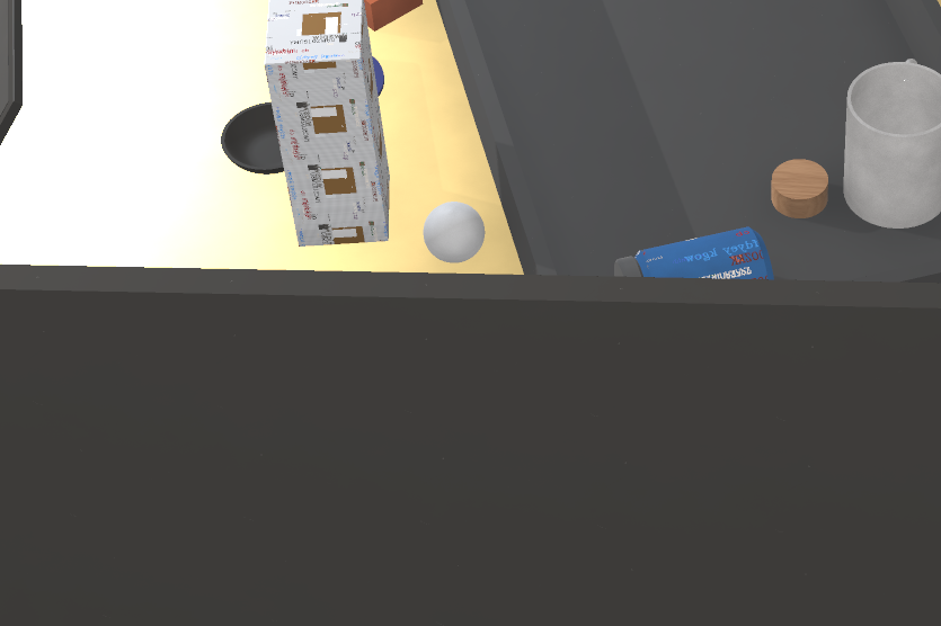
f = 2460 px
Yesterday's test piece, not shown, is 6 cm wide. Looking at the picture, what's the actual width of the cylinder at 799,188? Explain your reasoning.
Distance from the camera ≈ 201.3 cm
Edges: (772, 188), (827, 188)
Size in the image = 827 - 772 = 55 px
Real size = distance from the camera · size in the image / focal length = 201.3 · 55 / 2460 = 4.5 cm
